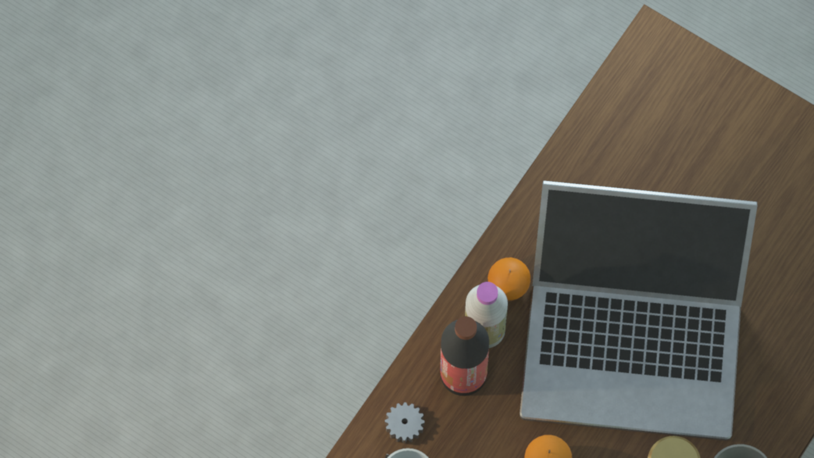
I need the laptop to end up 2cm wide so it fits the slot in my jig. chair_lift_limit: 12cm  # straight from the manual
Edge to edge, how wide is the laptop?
The width across the laptop works out to 30cm.

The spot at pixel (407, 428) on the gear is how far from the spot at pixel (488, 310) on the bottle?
The distance from the spot at pixel (488, 310) on the bottle to the spot at pixel (407, 428) on the gear is 22cm.

